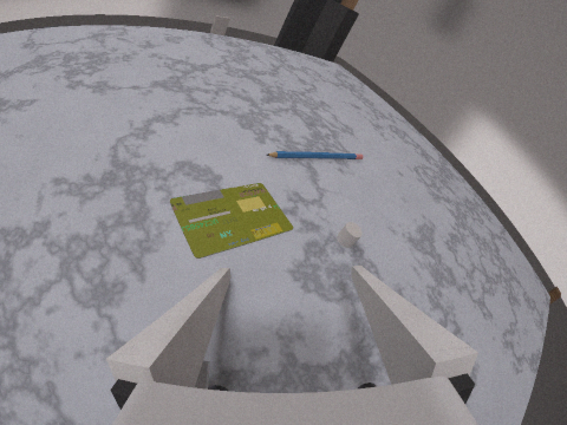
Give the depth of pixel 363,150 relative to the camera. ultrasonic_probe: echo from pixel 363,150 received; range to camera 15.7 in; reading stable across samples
15.7 in
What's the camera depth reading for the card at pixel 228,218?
about 8.4 in
